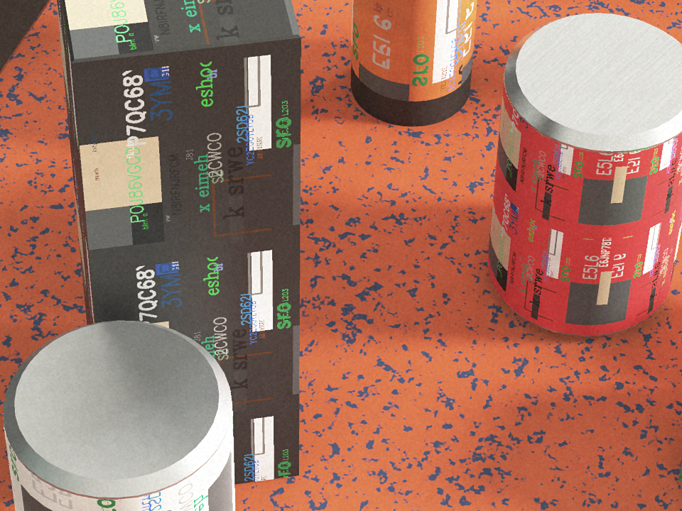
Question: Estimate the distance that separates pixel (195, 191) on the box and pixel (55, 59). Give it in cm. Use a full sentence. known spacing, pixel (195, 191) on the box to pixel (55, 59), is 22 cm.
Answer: From pixel (195, 191) on the box to pixel (55, 59) it is 22 cm.

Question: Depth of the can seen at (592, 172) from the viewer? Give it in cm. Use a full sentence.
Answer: The z-distance from the camera to the can seen at (592, 172) is 66.4 cm.

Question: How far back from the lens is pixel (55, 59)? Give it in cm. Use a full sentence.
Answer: Pixel (55, 59) is at a depth of 79.7 cm.

